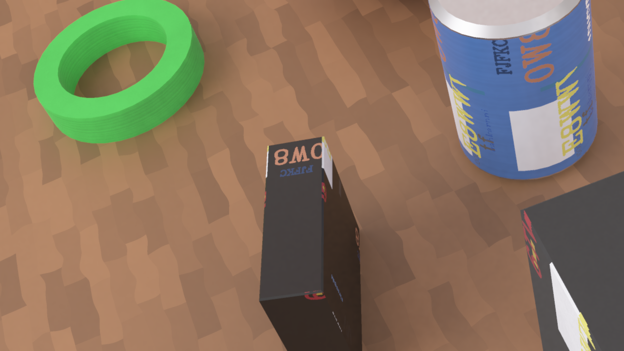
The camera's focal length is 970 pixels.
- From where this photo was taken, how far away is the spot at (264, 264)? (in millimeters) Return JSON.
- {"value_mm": 420}
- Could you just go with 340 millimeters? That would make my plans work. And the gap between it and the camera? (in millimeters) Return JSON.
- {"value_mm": 420}
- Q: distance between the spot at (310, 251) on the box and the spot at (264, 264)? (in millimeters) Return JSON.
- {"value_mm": 21}
